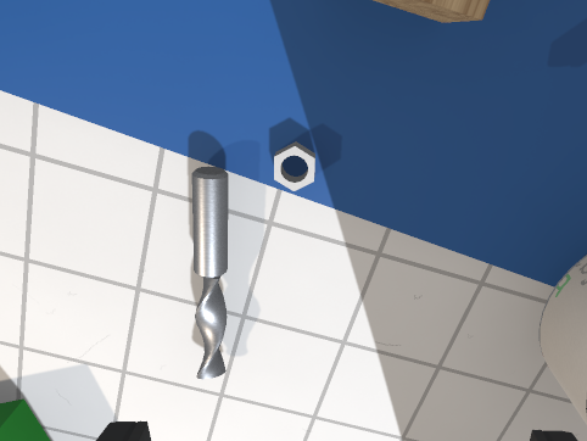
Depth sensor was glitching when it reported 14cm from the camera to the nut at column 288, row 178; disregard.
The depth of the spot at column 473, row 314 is 17.6cm.
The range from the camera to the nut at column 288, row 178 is 15.5cm.
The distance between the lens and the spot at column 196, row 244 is 15.9cm.
